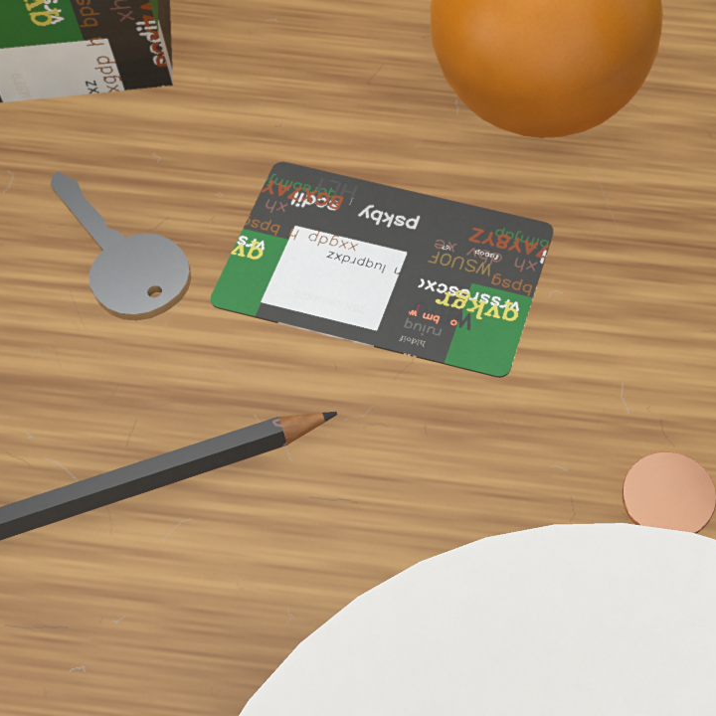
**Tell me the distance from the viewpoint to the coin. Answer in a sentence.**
The scene depth at the coin is 31.9 cm.

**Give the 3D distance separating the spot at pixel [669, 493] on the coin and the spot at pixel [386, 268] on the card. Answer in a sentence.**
From the spot at pixel [669, 493] on the coin to the spot at pixel [386, 268] on the card it is 10.2 cm.

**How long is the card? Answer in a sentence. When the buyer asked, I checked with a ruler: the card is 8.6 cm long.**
The longest visible dimension of the card is 8.6 cm.

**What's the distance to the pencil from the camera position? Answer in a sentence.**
The camera is separated from the pencil by 30.9 cm.

